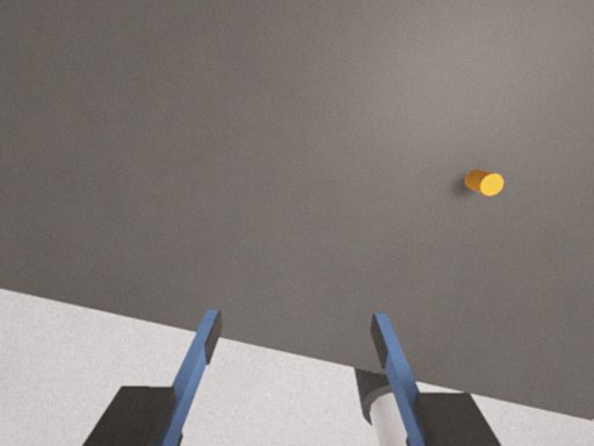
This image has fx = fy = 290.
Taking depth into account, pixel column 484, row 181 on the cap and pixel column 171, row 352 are 141.9 centimetres apart.
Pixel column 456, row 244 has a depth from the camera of 35.1 centimetres.
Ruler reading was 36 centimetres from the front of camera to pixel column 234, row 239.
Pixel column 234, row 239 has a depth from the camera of 36 centimetres.
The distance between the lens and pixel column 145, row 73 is 30.3 centimetres.
